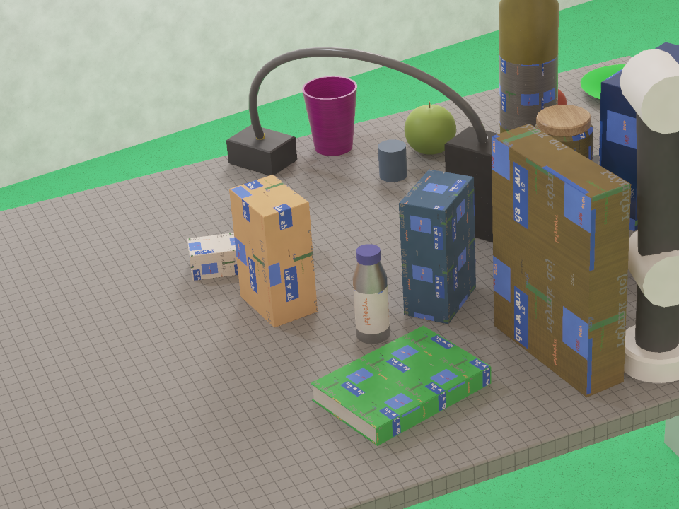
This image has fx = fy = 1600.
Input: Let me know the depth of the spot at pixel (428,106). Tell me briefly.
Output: Roughly 8 ft from the viewpoint.
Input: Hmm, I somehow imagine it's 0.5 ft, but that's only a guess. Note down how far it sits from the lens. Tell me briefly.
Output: I'd say 8 ft.
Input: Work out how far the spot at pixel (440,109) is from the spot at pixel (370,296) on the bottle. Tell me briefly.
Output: 1.7 ft or so.
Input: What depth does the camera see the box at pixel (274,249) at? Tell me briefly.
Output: Roughly 6.6 ft from the viewpoint.
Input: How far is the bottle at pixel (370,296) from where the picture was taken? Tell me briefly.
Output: Approximately 6.5 ft.
